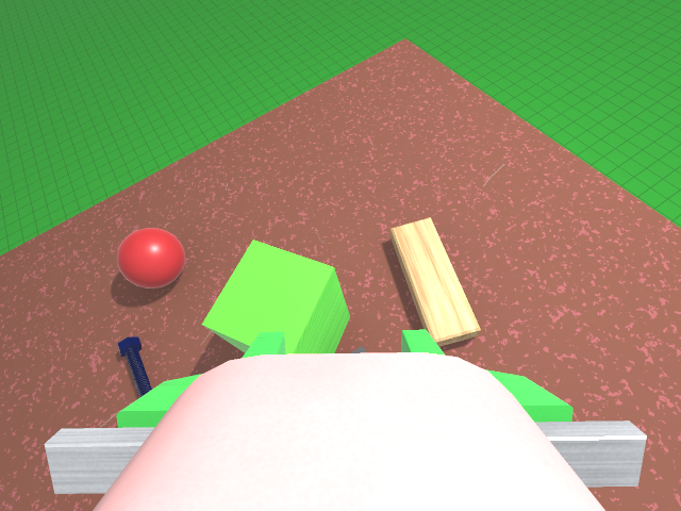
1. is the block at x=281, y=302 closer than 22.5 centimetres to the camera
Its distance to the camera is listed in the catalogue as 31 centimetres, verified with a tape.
no
